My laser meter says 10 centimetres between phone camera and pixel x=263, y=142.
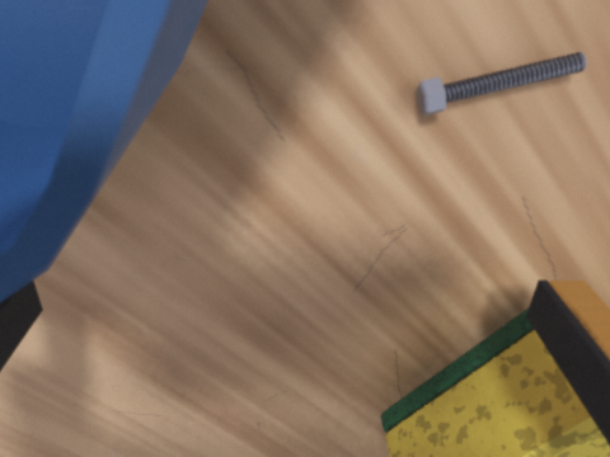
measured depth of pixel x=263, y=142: 10 centimetres.
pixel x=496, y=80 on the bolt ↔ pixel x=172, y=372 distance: 11 centimetres.
